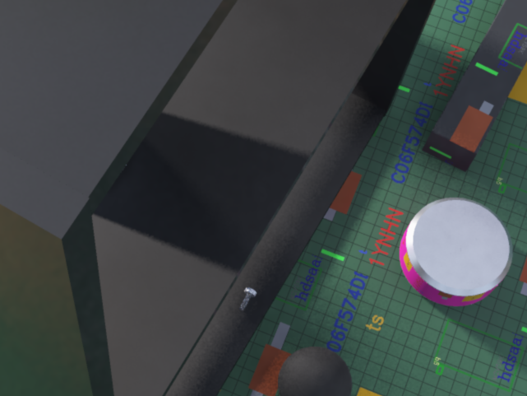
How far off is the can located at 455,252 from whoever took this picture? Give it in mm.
Approx. 882 mm
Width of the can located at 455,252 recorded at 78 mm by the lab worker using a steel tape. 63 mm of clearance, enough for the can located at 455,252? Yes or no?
No
